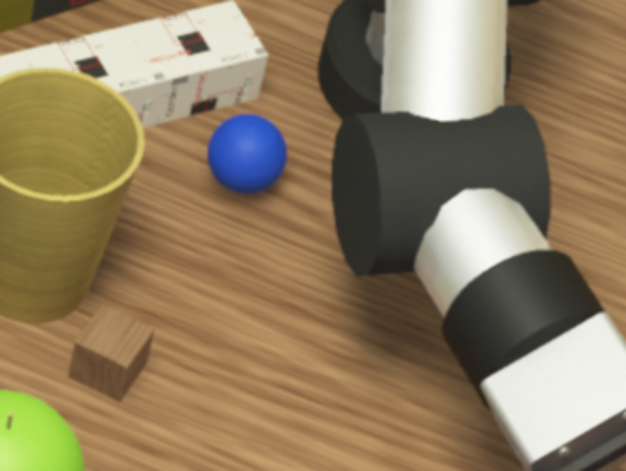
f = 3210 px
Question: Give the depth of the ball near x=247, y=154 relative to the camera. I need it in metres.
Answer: 1.7 meters.

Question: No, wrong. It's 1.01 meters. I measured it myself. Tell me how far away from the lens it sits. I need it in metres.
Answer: 1.01 meters.

